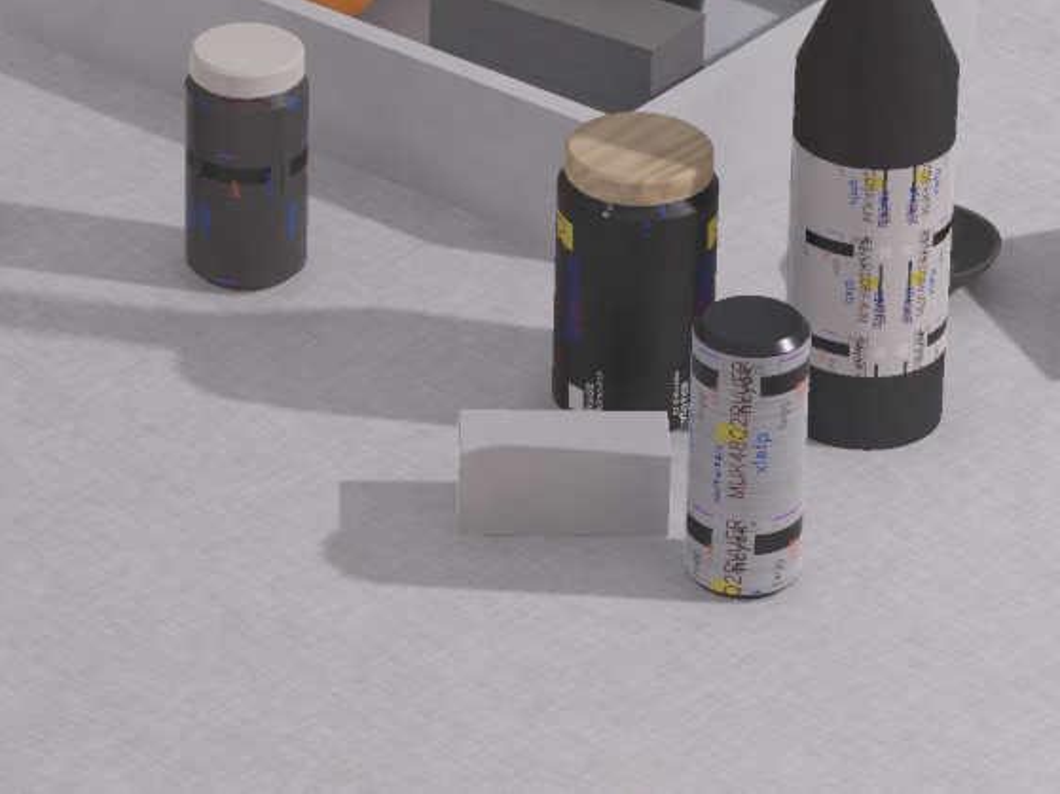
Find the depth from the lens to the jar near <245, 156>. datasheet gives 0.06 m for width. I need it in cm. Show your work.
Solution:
True span ≈ 6.0 cm, as given
Opposite edges: (184, 157), (308, 157)
Apparent span = 308 - 184 = 124 px
Focal length ≈ 8120 px
Distance from the camera = focal length · true span / apparent span = 8120 · 6.0 / 124 = 392.9 cm
